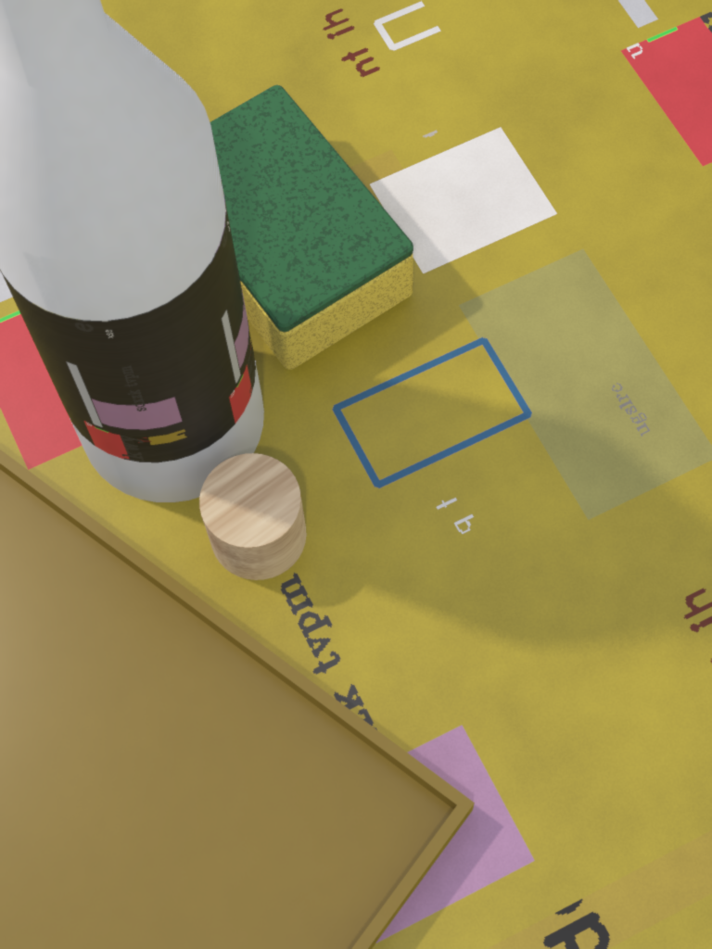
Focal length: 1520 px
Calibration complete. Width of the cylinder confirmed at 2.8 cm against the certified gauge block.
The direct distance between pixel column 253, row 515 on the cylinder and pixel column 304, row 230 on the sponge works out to 9.5 cm.
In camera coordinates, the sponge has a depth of 46.9 cm.
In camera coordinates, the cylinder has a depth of 43.4 cm.
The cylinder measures 2.8 cm across.
